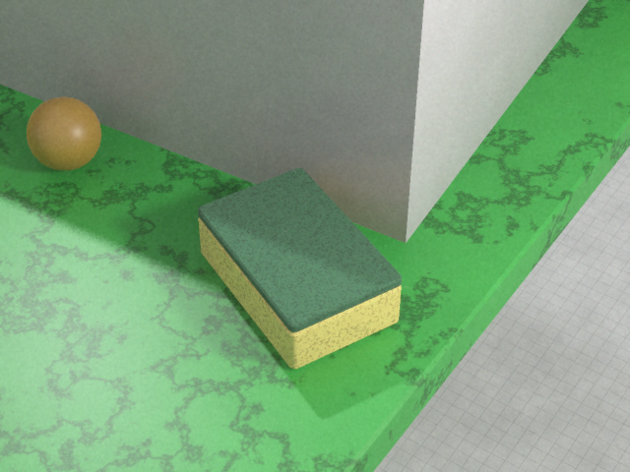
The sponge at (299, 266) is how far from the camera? 63.4cm
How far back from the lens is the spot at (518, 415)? 154cm
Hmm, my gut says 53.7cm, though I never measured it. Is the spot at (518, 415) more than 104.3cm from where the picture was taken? yes
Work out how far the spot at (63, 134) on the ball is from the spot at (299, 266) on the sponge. 17cm
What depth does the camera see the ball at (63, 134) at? 70.9cm
